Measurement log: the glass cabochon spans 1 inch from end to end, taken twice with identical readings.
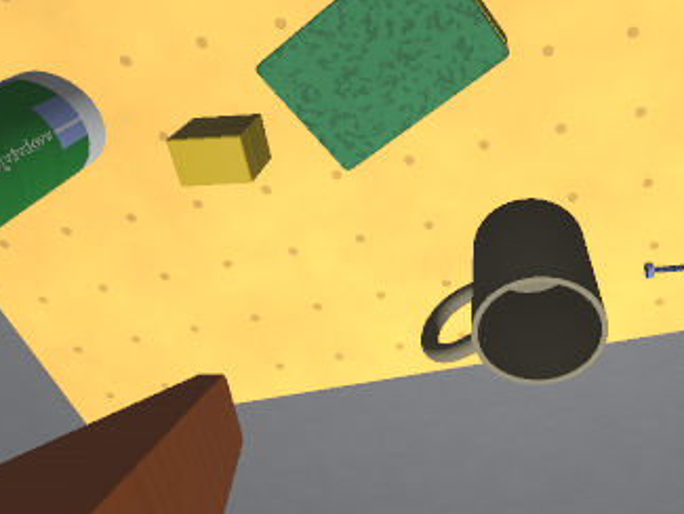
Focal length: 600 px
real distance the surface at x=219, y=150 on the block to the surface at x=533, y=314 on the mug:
7.4 inches.
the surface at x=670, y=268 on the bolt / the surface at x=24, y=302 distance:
15.7 inches.
